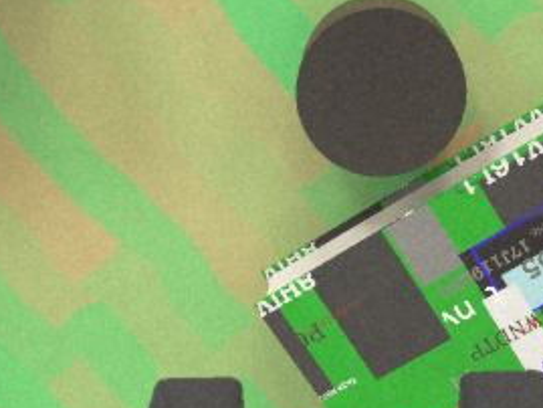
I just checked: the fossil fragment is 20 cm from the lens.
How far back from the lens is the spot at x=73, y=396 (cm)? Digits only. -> 26
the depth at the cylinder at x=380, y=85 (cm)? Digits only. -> 21
